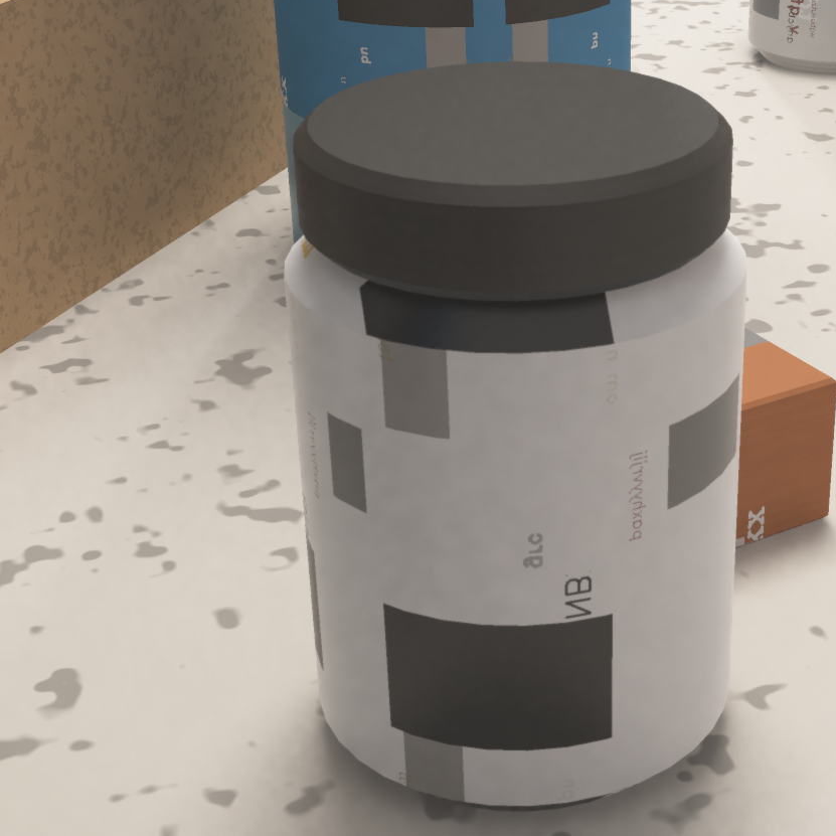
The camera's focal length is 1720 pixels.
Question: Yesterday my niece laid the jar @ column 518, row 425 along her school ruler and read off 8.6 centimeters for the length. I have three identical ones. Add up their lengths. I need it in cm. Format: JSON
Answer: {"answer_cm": 25.8}

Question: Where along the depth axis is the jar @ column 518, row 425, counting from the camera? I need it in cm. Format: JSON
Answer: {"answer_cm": 17.3}

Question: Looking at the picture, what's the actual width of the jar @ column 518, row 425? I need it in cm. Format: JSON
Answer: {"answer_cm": 4.9}

